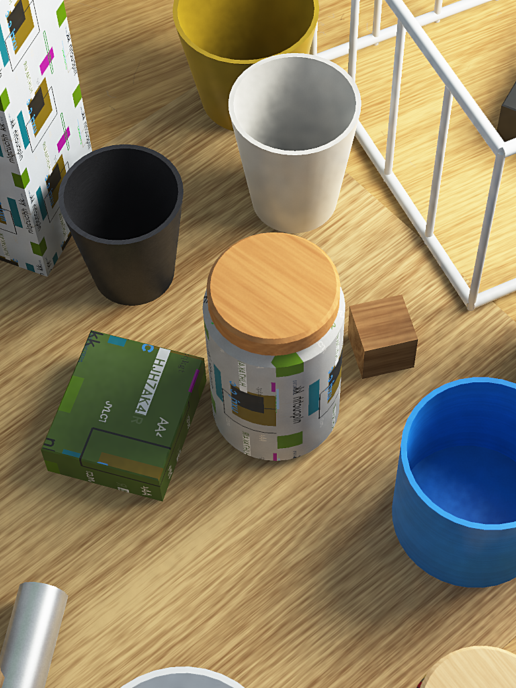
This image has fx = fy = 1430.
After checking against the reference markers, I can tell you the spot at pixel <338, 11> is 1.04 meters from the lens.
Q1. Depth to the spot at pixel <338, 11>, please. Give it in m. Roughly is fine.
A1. 1.04 meters

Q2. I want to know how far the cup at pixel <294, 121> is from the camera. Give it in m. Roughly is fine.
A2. around 0.93 meters

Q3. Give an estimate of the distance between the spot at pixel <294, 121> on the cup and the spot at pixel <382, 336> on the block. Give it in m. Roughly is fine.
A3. around 0.17 meters

